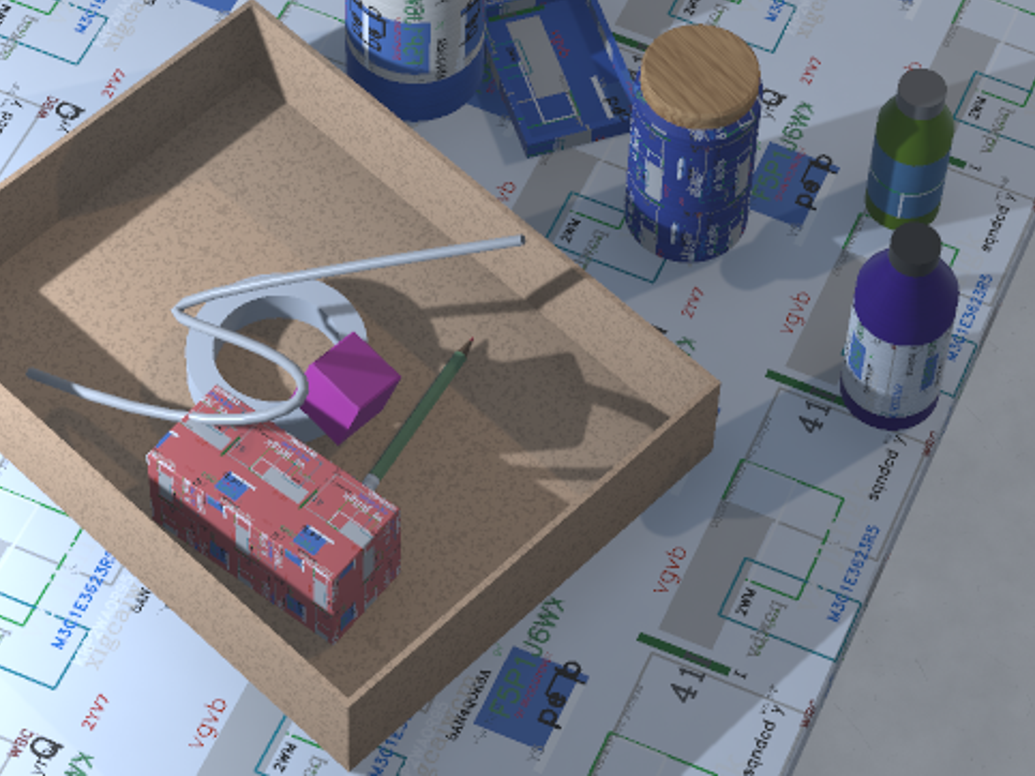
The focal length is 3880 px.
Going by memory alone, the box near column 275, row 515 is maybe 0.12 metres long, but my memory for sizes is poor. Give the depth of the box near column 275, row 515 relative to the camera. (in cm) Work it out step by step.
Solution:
Real size ≈ 15.2 cm
Edge pixels: (165, 436), (383, 588)
Apparent size = √((383 - 165)² + (588 - 436)²) = 266 px
Distance from the camera = focal length · real size / apparent size = 3880 · 15.2 / 266 = 221.7 cm
